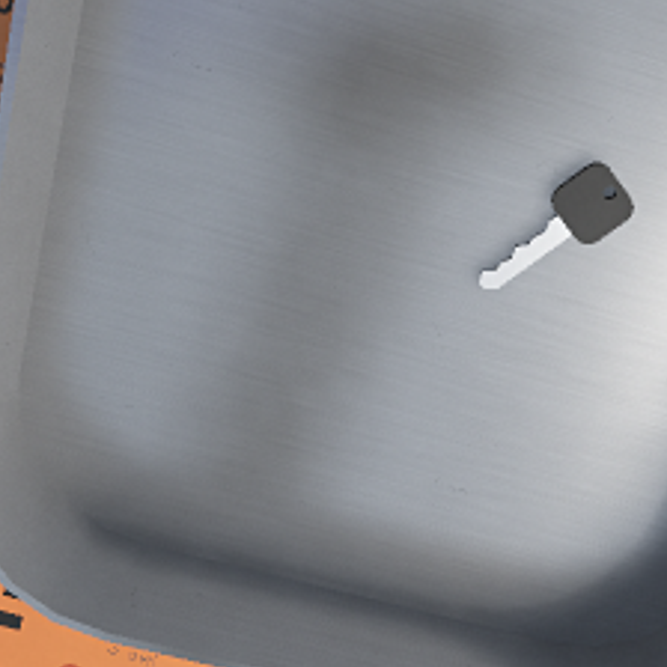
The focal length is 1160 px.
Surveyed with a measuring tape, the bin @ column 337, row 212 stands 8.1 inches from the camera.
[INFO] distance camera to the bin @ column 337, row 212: 8.1 inches
